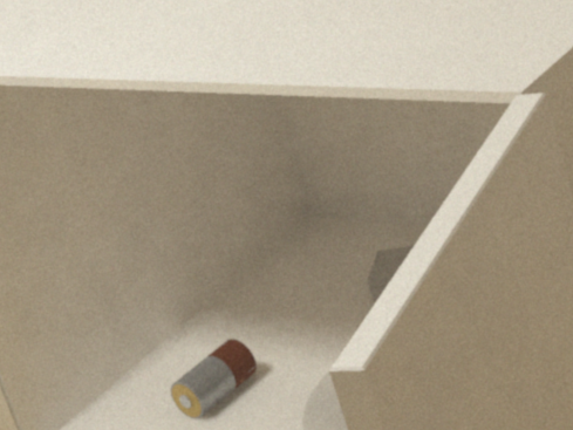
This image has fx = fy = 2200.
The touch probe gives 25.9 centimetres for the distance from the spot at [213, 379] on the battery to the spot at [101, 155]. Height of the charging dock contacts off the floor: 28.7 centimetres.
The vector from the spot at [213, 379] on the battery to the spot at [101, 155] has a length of 25.9 centimetres.
